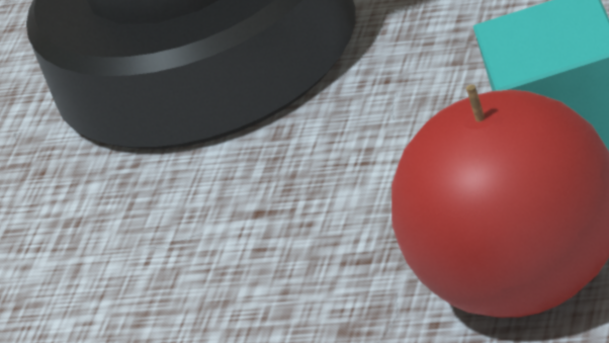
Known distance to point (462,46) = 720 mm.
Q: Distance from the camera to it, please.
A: You said it's 720 mm.
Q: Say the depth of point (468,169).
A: That's 596 mm.
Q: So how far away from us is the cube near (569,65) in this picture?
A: The depth is 642 mm.
